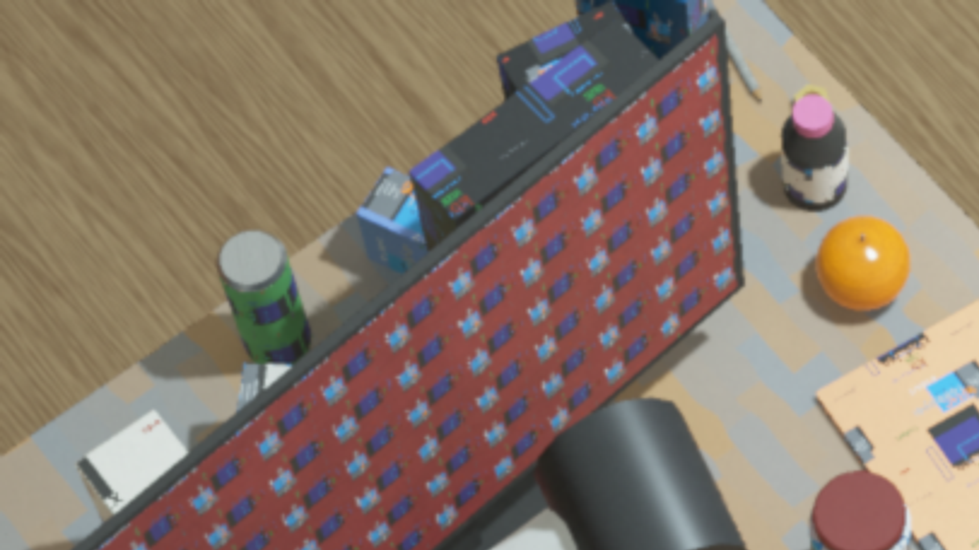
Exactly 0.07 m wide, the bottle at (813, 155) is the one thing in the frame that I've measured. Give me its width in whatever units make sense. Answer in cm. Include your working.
Real size ≈ 7.0 cm (as stated)
No estimate is needed, so the answer is 7.0 cm.
